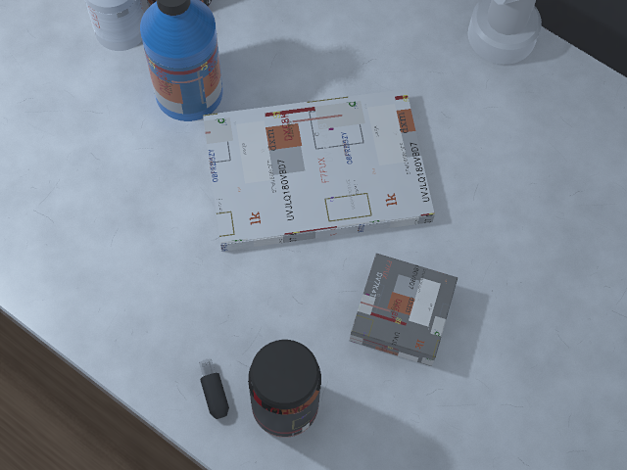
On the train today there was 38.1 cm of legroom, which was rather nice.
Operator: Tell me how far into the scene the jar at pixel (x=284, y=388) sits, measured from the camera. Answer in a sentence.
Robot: That's 82.7 cm.
